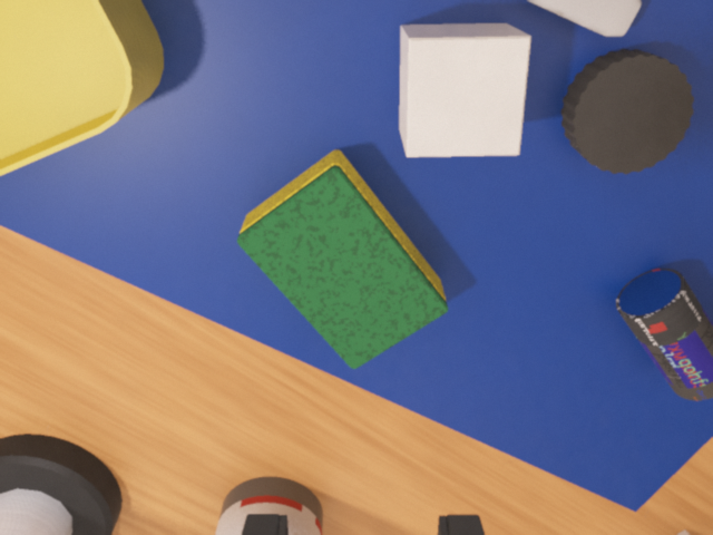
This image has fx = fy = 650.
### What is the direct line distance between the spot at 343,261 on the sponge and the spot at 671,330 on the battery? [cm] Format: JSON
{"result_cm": 15.5}

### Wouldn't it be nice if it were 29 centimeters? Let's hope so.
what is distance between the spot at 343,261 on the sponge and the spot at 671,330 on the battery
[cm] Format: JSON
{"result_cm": 15.5}

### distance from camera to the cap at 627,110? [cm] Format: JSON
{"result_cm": 27.2}

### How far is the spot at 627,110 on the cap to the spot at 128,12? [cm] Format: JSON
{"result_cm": 20.3}

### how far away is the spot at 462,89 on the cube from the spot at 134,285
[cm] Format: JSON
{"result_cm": 18.8}

